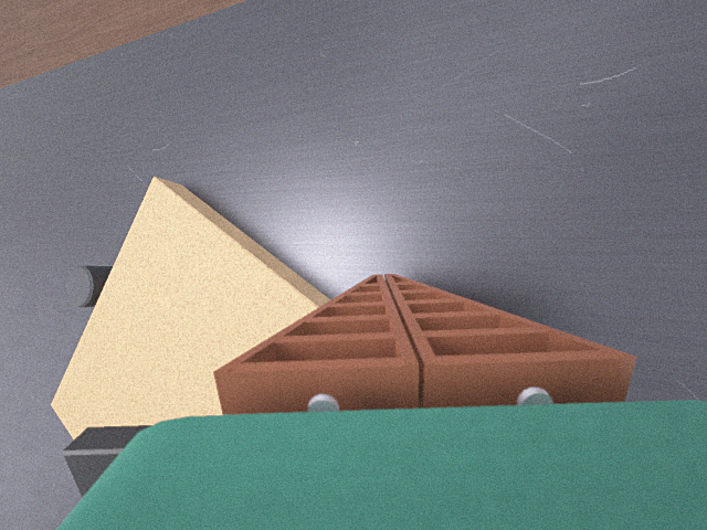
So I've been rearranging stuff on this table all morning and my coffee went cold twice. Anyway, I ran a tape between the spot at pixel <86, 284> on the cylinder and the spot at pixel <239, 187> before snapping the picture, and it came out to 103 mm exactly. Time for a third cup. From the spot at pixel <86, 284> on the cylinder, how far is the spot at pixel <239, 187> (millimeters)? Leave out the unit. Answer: 103
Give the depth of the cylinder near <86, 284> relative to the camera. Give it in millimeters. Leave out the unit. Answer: 164
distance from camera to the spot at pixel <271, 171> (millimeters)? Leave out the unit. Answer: 145
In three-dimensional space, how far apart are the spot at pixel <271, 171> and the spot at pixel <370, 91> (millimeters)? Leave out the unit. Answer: 58
